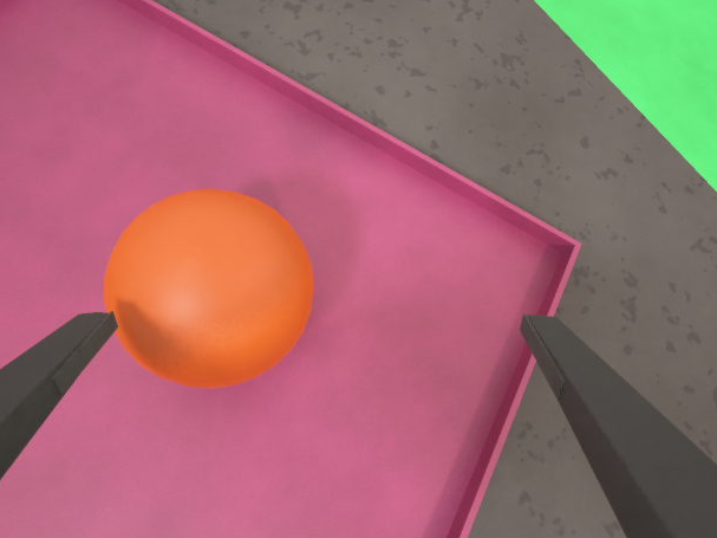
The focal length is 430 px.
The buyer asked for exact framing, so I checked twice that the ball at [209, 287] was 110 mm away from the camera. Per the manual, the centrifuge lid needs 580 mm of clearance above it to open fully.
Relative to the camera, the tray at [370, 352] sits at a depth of 174 mm.
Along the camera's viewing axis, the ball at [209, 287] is 110 mm out.
